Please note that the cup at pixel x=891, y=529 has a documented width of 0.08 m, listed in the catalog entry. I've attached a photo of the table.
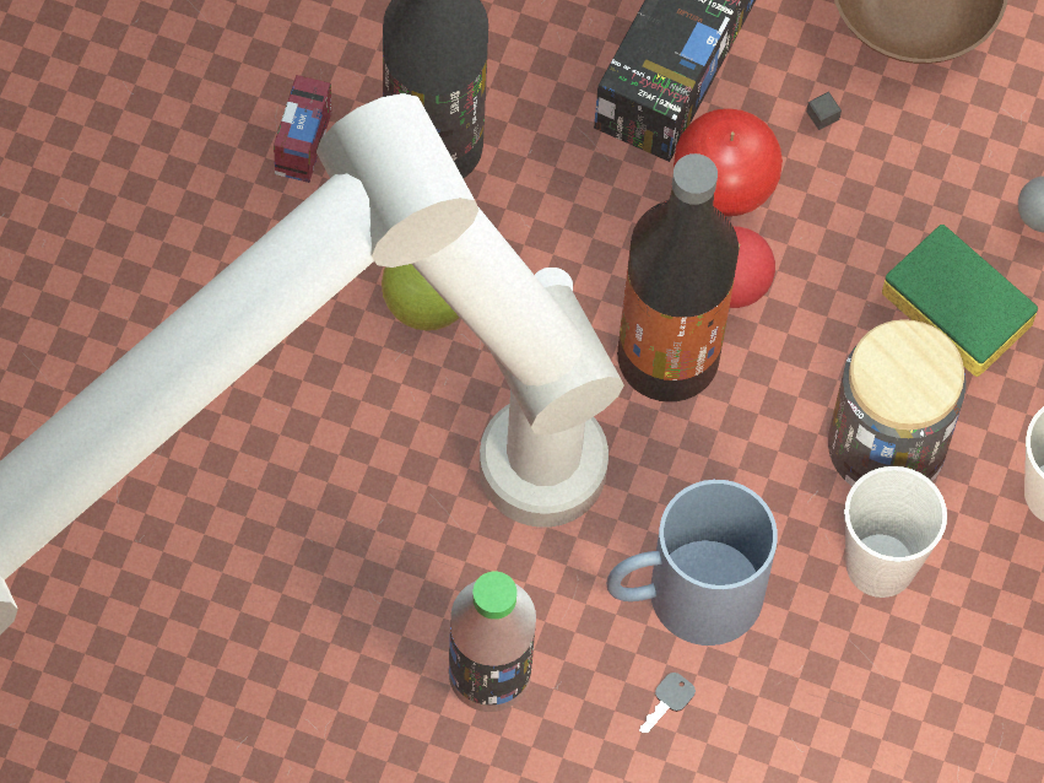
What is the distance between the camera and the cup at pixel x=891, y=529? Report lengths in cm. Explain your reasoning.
True size = 8.0 cm (as stated)
Opposite edges: (845, 532), (944, 532)
Size in the image = 944 - 845 = 99 px
Focal length ≈ 4160 px
Distance = focal length · true size / size in the image = 4160 · 8.0 / 99 = 336.2 cm
